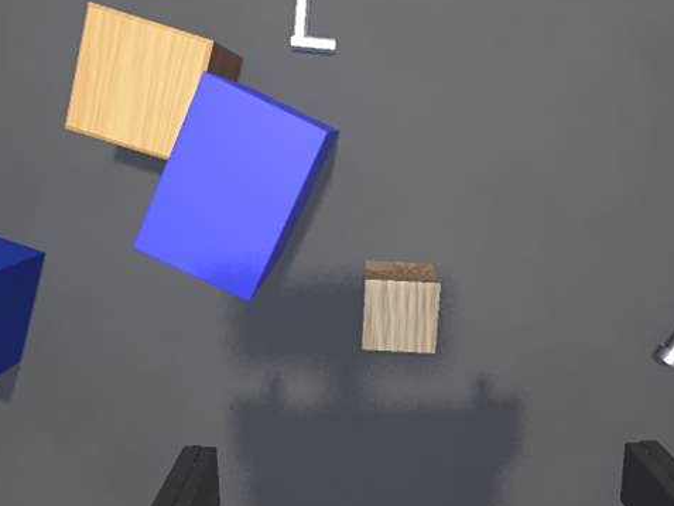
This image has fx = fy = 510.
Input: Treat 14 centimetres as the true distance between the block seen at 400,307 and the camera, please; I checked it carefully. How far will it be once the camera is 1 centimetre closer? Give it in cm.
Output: 13 centimetres.
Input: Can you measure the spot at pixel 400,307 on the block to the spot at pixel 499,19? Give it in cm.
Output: ~8.5 centimetres.
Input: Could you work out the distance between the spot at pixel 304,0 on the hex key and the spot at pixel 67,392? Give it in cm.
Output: ~14.7 centimetres.
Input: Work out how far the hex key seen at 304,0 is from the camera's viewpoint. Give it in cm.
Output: ~13.8 centimetres.
